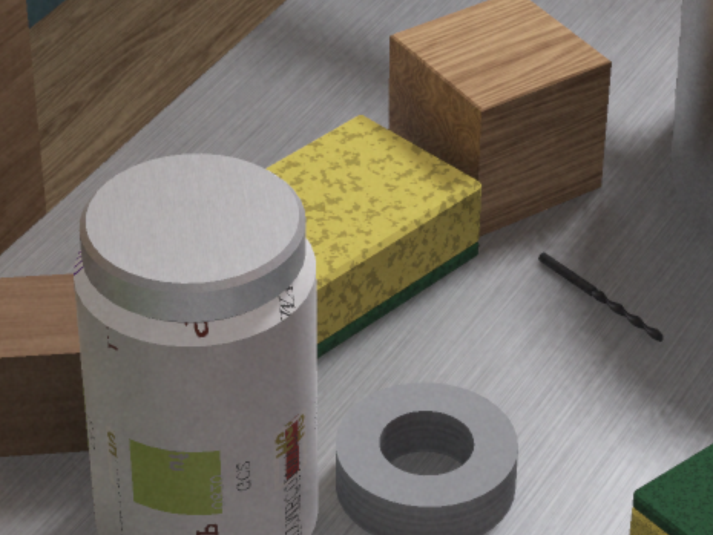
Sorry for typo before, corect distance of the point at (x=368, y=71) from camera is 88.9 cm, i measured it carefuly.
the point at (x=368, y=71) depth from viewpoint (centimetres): 88.9
